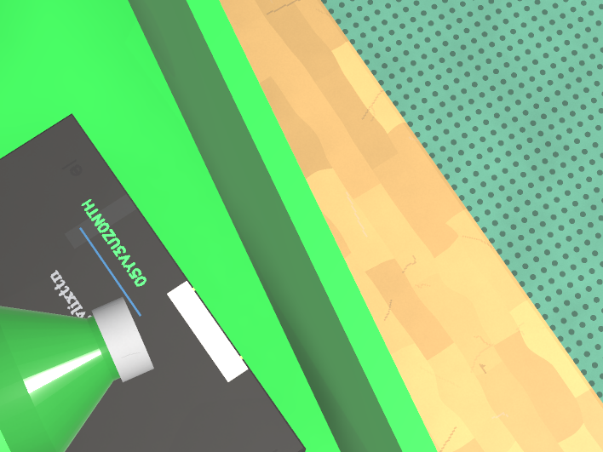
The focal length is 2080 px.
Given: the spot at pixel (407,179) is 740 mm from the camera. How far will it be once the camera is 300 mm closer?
440 mm
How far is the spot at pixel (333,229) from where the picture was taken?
734 mm
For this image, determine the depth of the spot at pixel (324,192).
737 mm
